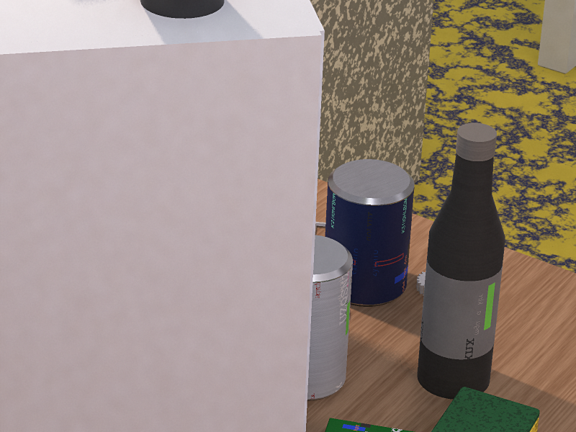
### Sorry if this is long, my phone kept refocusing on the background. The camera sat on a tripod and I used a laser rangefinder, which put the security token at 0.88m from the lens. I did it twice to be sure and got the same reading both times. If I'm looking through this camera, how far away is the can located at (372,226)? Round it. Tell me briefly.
1.6m, roughly.

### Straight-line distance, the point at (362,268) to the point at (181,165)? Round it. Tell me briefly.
About 0.4m.

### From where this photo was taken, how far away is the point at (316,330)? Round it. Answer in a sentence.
Its depth is about 1.5m.

